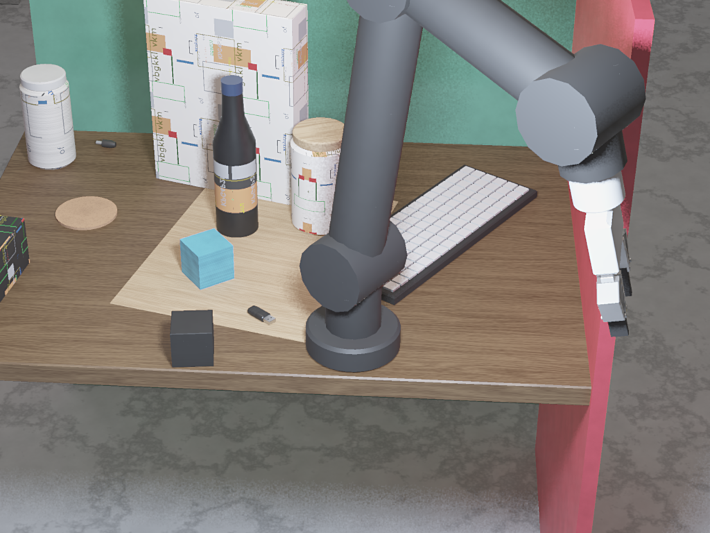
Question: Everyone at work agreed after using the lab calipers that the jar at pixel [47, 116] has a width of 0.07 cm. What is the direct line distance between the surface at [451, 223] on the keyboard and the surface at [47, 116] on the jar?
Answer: 0.62 m

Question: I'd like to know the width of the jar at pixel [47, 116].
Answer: It looks closer to 0.07 m, so I'd double-check that 0.07 cm.

